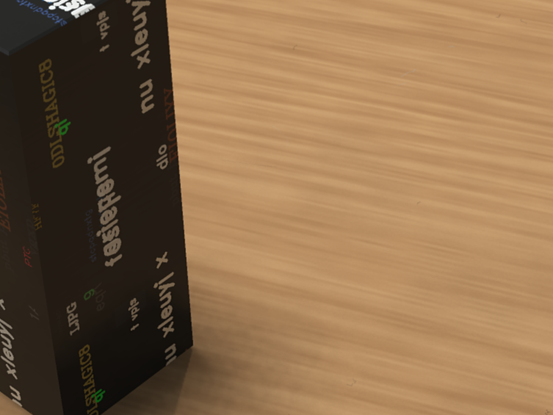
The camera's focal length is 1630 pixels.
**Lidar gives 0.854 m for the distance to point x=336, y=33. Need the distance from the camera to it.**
0.854 m

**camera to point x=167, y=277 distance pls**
Approx. 0.636 m

